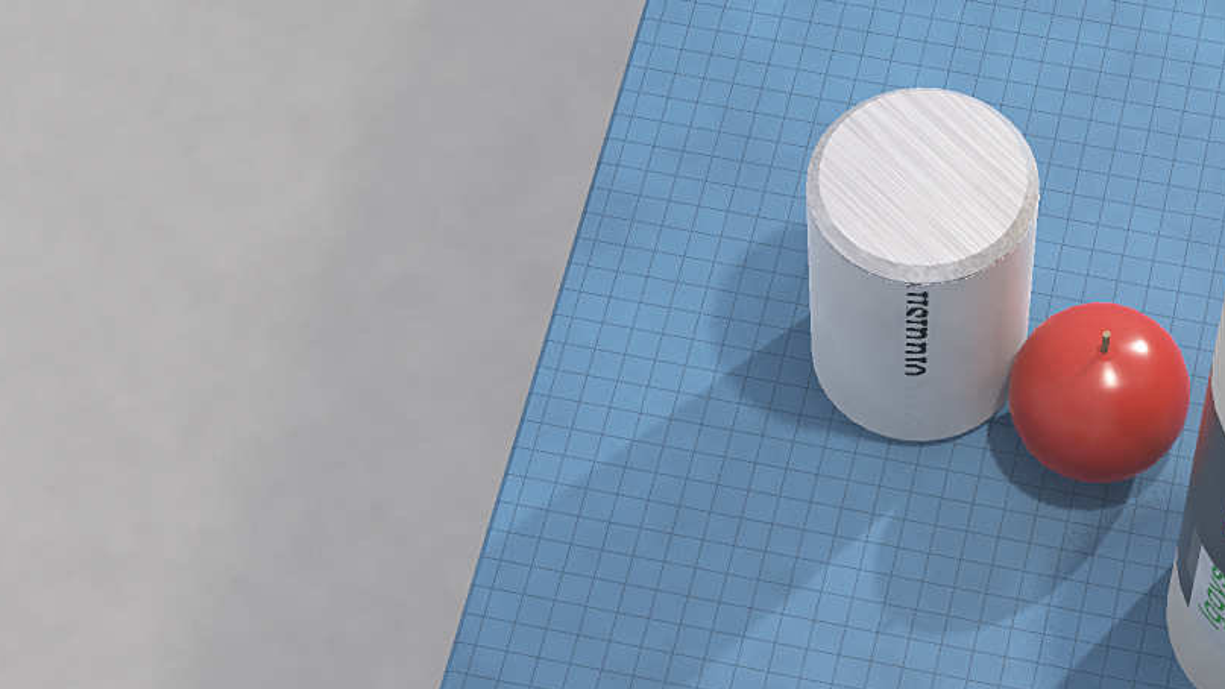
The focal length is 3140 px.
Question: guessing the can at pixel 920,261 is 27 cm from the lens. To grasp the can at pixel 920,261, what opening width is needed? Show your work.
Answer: Distance: about 100.4 cm
Edges: (809, 264), (1032, 264)
Apparent span = 1032 - 809 = 223 px
Physical span = distance * apparent span / focal length = 100.4 * 223 / 3140 = 7.1 cm
